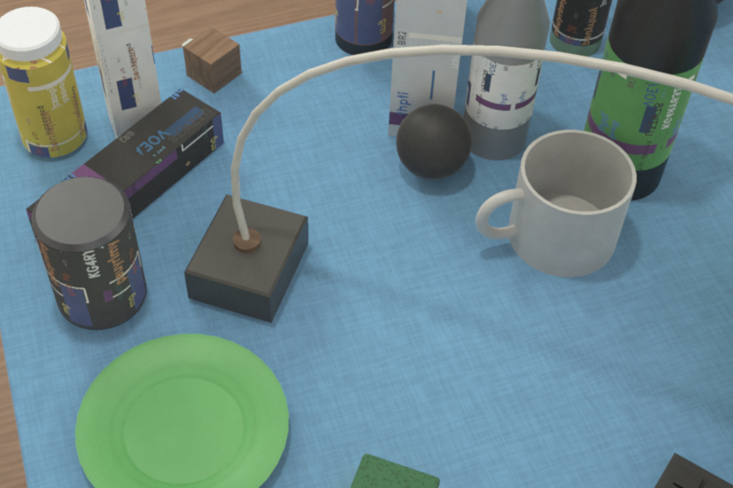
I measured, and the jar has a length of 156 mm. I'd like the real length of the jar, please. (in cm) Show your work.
True size = 15.6 cm (from the question)
There's nothing to calculate: the length is 15.6 cm.
